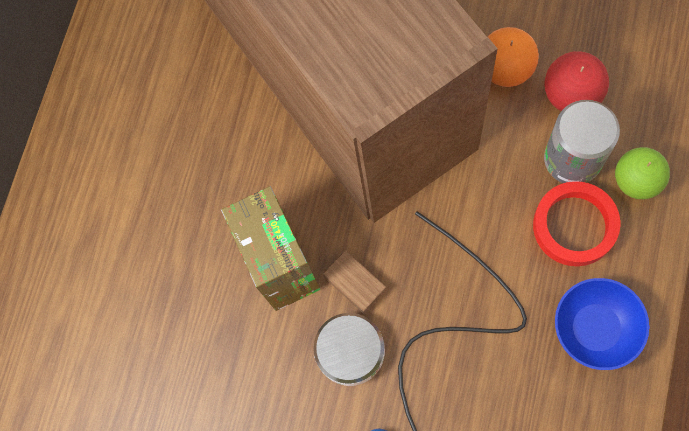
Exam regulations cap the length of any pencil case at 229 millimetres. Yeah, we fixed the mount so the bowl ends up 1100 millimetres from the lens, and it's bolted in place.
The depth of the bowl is 1100 millimetres.
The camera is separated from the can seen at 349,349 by 1084 millimetres.
